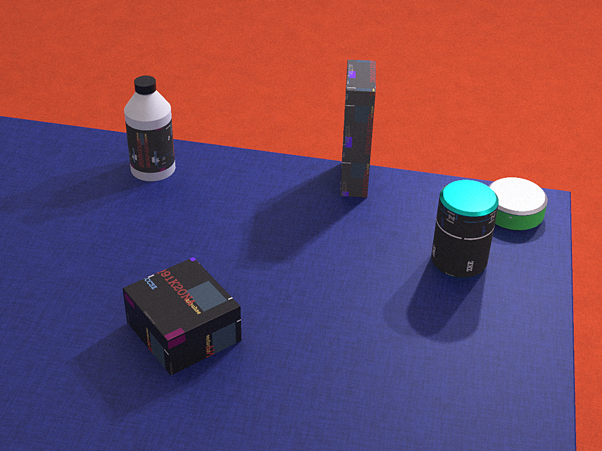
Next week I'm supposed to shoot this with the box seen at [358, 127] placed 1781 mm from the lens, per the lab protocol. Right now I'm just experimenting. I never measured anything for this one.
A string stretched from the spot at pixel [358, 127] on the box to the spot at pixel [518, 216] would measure 248 mm.
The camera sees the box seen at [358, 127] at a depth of 1317 mm.
